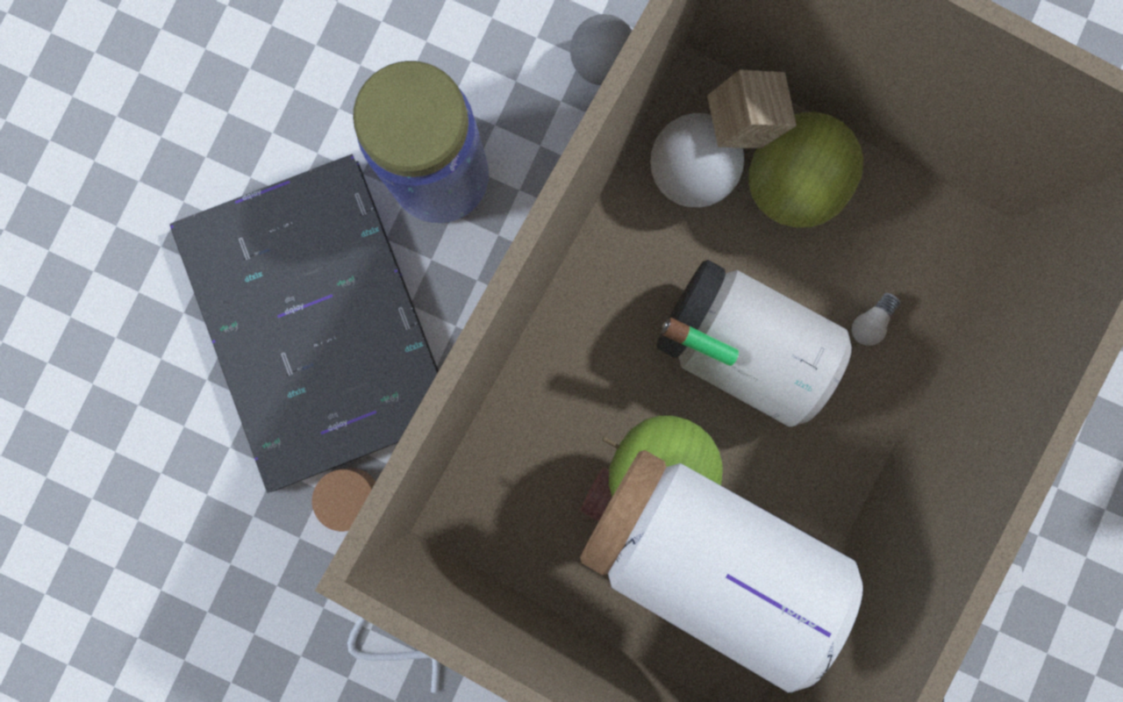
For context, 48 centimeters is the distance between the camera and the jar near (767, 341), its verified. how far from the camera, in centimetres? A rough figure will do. 48
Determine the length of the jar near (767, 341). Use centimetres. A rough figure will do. 10
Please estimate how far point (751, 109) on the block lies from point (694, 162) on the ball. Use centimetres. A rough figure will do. 5
